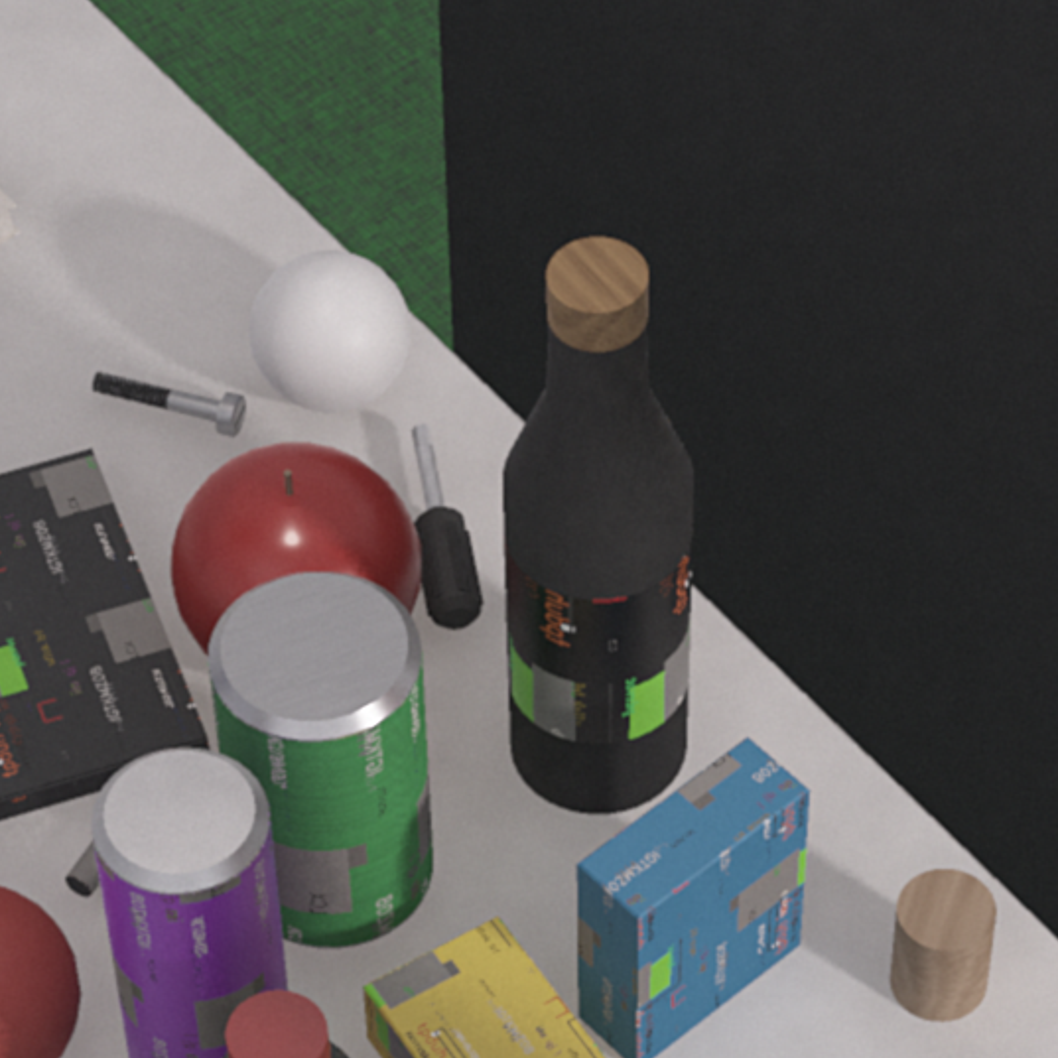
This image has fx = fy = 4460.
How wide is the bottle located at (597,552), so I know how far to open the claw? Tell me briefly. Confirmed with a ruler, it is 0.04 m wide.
Edge to edge, the bottle located at (597,552) spans 0.04 m.
